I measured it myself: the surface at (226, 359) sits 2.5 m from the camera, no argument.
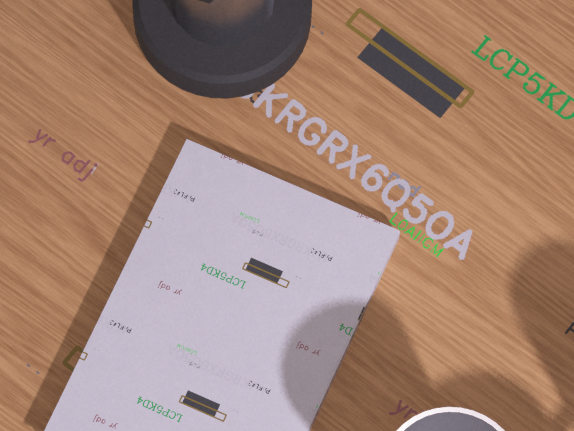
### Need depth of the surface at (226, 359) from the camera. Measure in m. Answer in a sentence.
That's given as 2.5 m.

